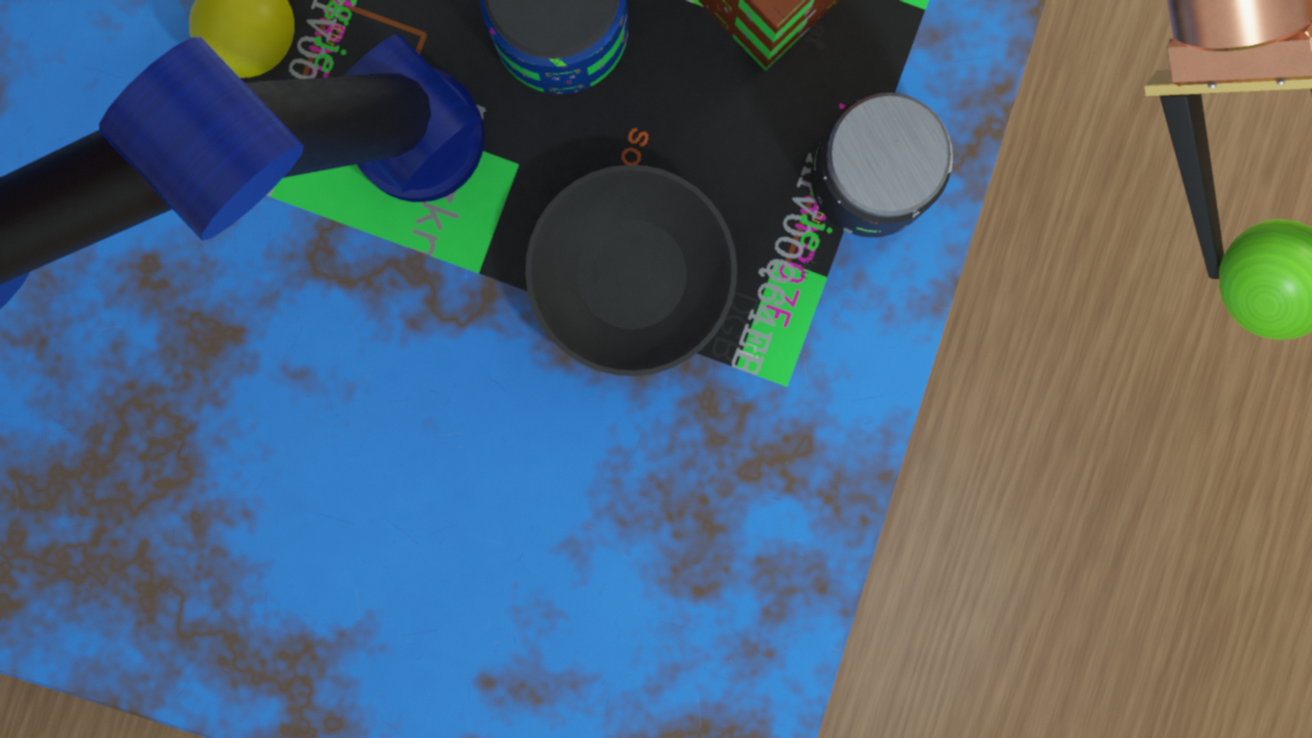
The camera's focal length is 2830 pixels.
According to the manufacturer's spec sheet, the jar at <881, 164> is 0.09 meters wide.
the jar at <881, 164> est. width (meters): 0.09
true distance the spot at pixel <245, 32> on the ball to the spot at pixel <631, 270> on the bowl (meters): 0.34
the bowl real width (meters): 0.15
